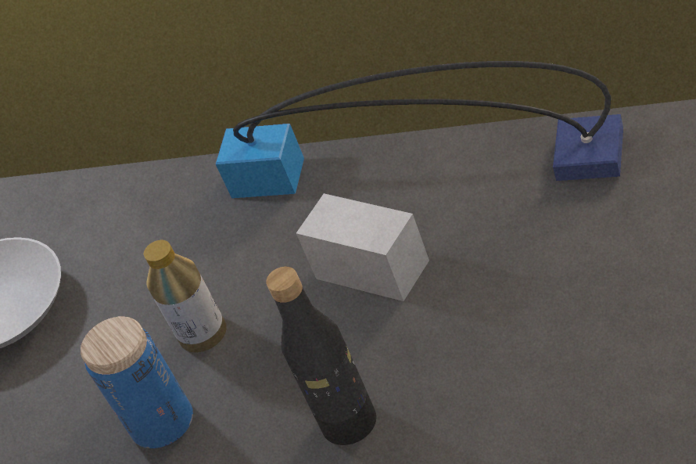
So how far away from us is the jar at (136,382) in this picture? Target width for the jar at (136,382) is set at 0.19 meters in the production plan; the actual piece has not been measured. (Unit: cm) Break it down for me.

Physical size ≈ 7.1 cm
Opposite edges: (107, 401), (166, 363)
Size in pixels = sqrt((166 - 107)^2 + (401 - 363)^2) = 70 px
Focal length ≈ 1530 px
Distance = focal length * physical size / size in pixels = 1530 * 7.1 / 70 = 155.2 cm
